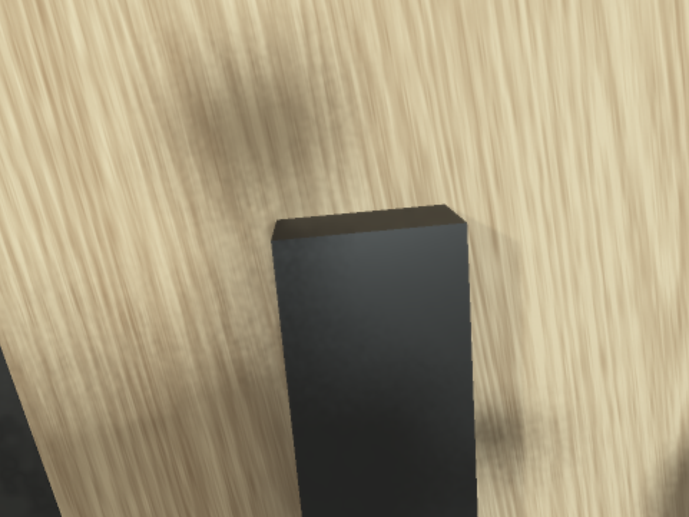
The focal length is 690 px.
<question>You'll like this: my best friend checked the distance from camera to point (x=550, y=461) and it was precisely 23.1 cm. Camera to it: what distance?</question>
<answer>The stated value is 23.1 cm.</answer>
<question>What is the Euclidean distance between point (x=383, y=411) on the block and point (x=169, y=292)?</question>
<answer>I get 7.5 cm.</answer>
